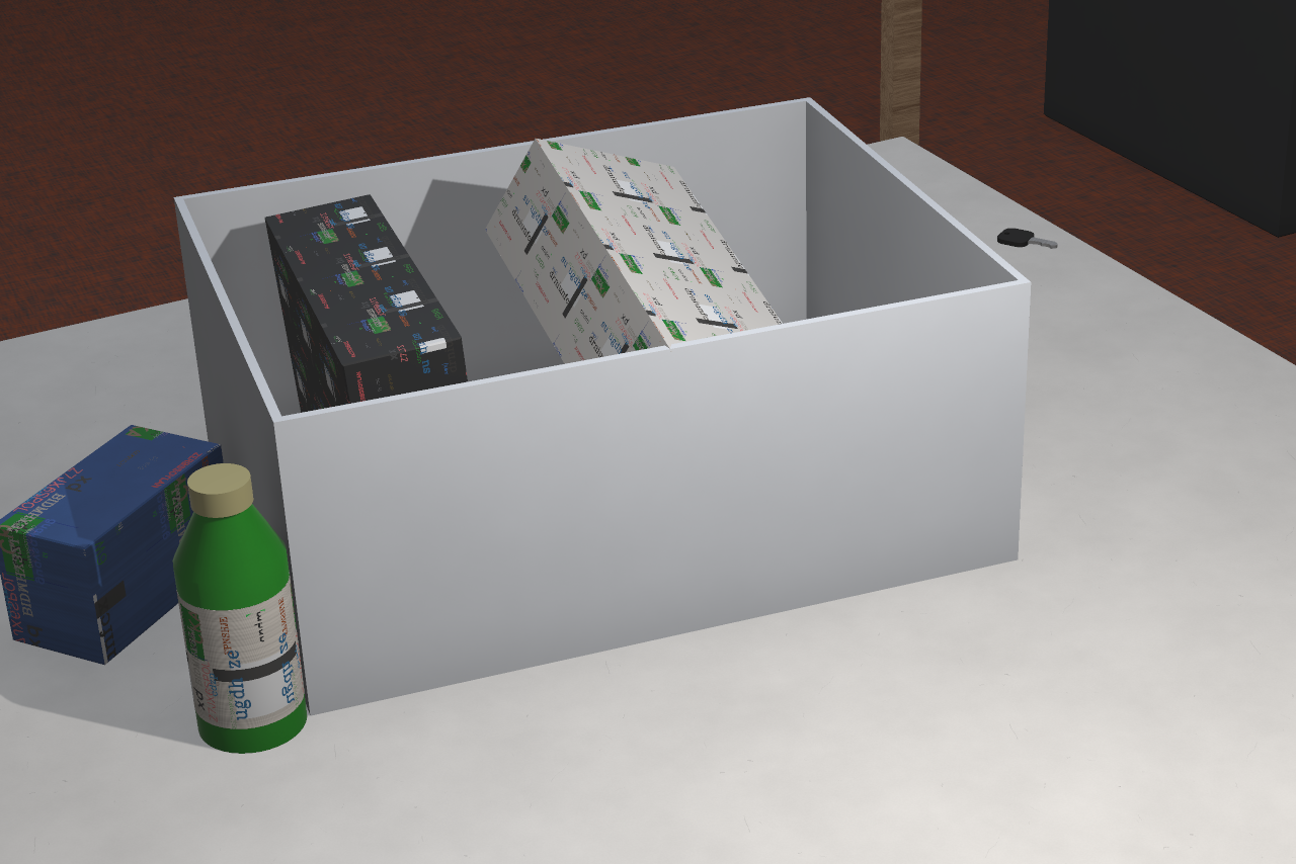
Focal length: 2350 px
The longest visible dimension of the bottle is 14.8 cm.
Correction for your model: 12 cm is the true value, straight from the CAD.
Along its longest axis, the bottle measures 12 cm.
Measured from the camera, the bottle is 91.8 cm away.
